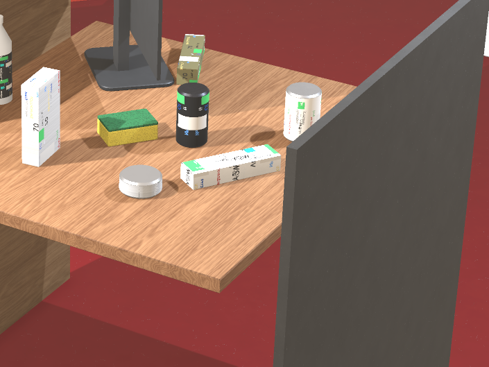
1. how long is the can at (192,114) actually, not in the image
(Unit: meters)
Roughly 0.13 metres at its longest.
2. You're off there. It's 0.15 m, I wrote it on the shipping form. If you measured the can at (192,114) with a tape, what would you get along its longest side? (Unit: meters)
Using the given value, 0.15 metres.
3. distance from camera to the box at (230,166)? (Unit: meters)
4.14 metres from the camera.
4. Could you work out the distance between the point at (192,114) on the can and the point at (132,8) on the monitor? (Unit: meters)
0.42 metres
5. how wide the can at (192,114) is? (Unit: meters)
0.07 metres
